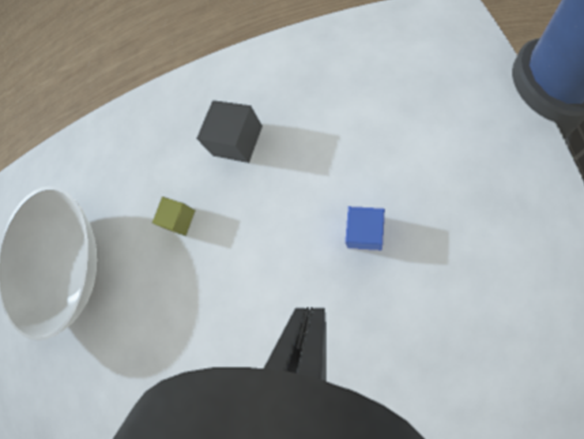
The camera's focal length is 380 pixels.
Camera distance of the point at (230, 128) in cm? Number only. 28.9
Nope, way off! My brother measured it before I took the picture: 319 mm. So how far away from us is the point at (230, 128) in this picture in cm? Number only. 31.9
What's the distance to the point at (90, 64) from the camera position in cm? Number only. 148.7
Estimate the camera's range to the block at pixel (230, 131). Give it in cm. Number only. 31.8
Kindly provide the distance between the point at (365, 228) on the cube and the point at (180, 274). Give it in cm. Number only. 17.4
